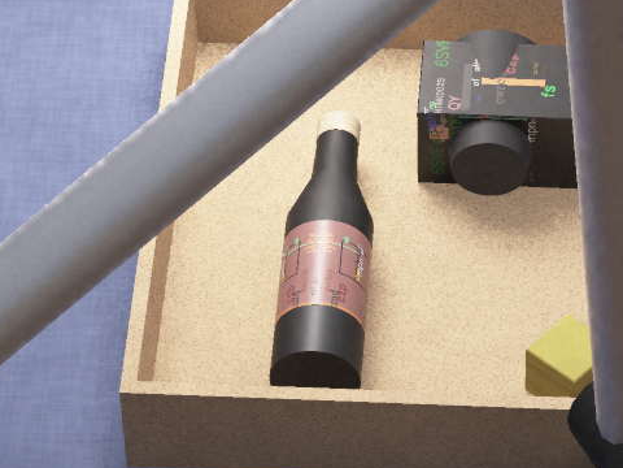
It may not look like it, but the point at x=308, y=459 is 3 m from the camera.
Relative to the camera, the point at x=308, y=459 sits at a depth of 3 m.
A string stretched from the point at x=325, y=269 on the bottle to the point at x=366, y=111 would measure 0.26 m.
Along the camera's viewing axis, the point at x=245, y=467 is 3.01 m out.
